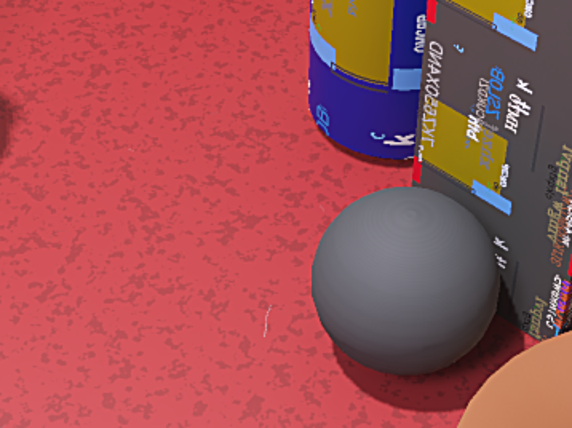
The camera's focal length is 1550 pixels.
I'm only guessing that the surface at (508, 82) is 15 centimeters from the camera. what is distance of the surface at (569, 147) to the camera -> around 50.3 centimeters
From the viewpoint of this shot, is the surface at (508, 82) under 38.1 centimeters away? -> no
